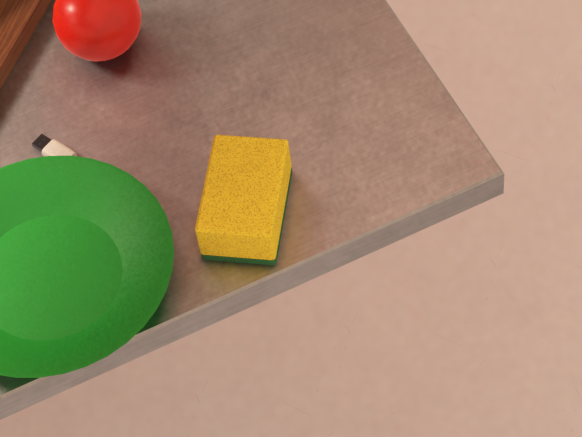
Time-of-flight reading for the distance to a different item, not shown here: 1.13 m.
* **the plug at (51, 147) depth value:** 1.33 m
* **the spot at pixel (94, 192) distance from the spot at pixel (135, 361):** 0.71 m
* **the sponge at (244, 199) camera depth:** 1.25 m
